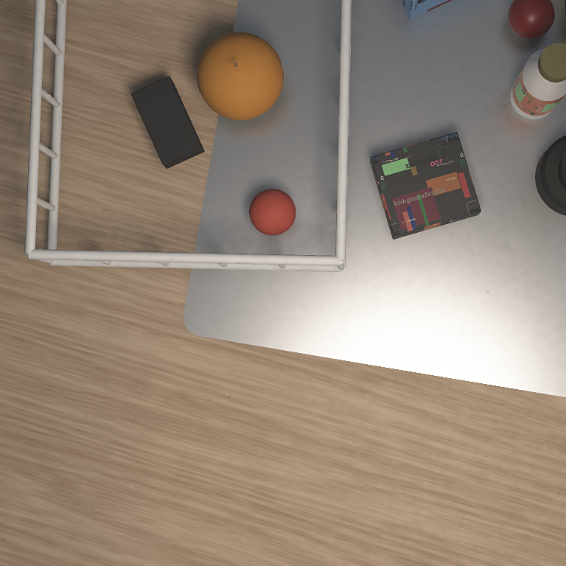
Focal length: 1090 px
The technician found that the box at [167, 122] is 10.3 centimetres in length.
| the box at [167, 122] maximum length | 10.3 centimetres |
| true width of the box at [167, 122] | 5.3 centimetres |
